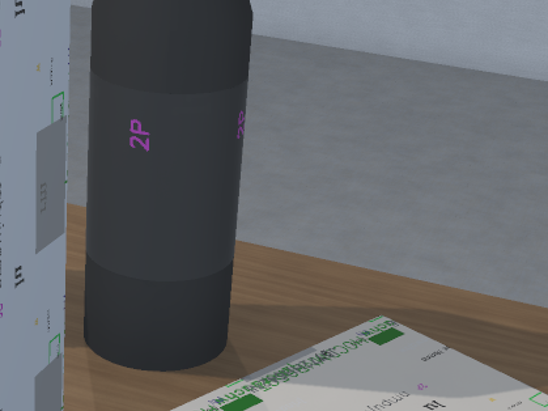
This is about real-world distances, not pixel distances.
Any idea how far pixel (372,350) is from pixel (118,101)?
About 0.155 meters.
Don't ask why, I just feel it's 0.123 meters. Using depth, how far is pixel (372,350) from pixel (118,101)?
Around 0.155 meters, point to point.
